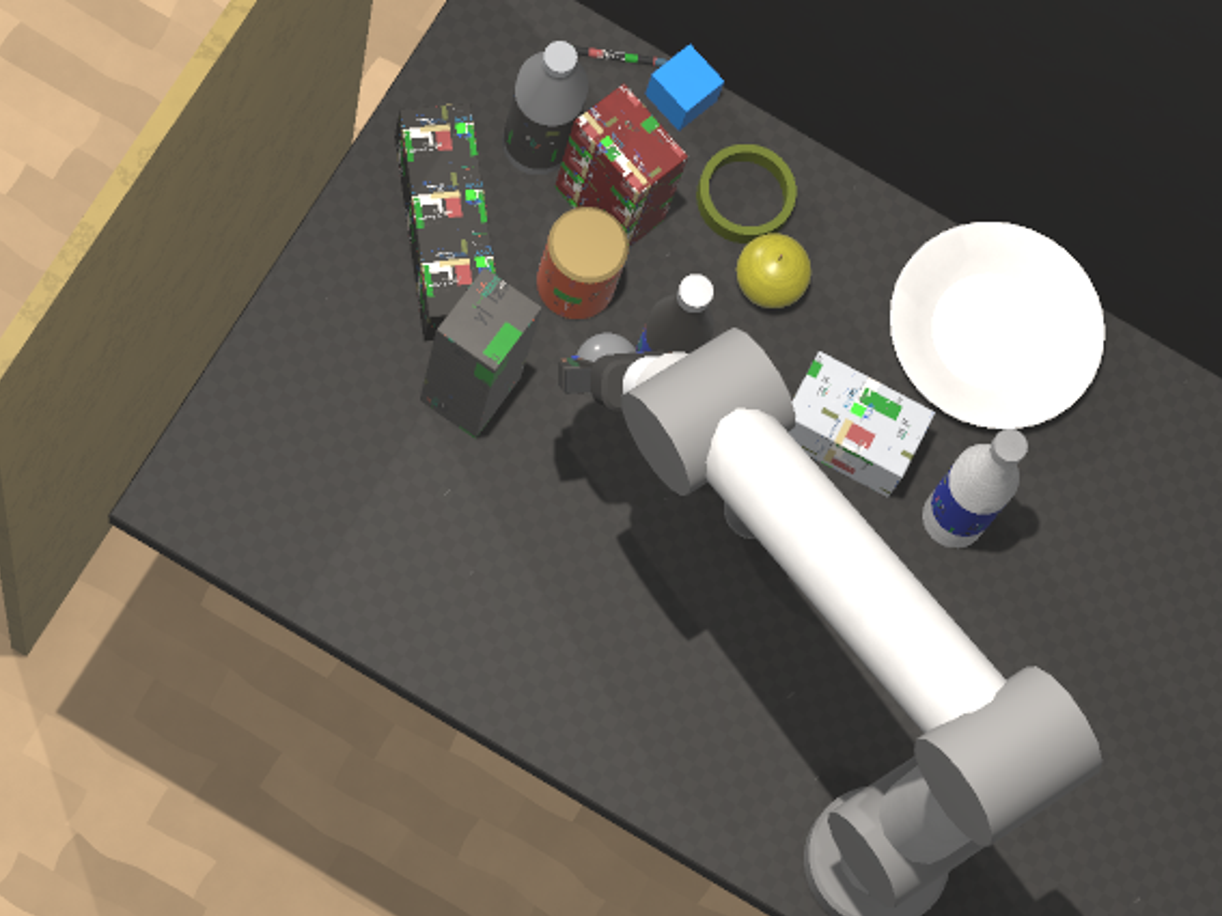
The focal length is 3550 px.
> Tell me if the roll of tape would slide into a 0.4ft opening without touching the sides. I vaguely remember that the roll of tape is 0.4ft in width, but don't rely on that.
yes
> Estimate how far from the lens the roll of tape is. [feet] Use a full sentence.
The roll of tape has a depth from the camera of 11.1ft.
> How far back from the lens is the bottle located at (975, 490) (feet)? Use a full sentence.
Measured from the camera, the bottle located at (975, 490) is 10.4ft away.
